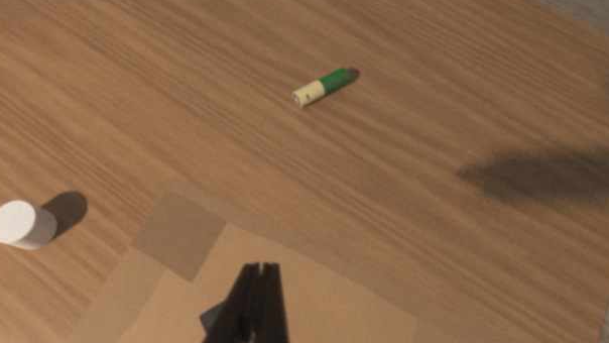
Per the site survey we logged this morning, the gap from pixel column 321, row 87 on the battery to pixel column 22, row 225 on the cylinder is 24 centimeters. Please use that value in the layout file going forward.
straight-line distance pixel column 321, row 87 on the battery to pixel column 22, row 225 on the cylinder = 24 centimeters
